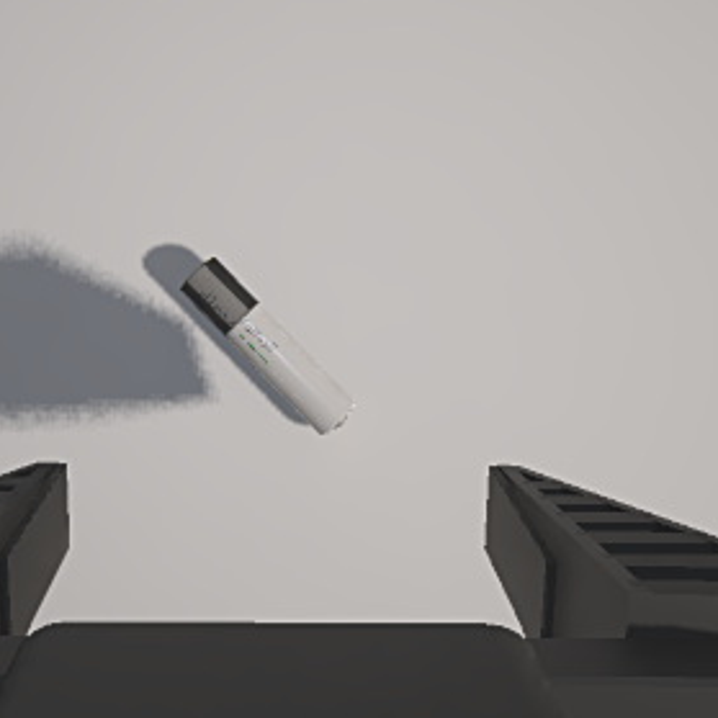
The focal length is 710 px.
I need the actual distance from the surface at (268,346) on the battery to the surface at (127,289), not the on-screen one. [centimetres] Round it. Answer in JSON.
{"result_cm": 3}
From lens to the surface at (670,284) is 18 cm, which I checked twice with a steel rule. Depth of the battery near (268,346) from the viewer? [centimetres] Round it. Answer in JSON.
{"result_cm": 14}
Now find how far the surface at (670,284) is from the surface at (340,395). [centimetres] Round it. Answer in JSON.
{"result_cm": 9}
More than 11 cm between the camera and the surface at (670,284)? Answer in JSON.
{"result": true}
